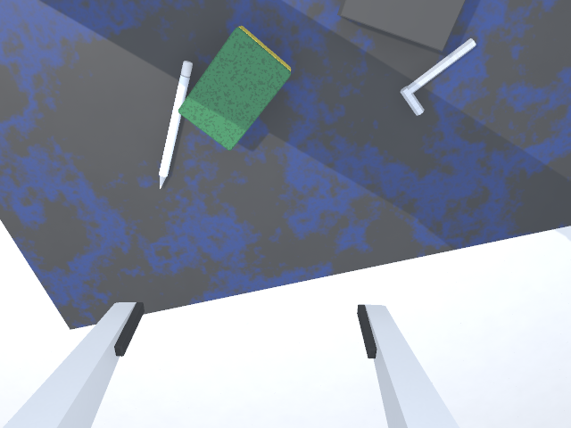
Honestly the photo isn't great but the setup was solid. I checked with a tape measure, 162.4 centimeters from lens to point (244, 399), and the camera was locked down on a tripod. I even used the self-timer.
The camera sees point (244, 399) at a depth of 162.4 centimeters.
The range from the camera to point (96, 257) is 52.7 centimeters.
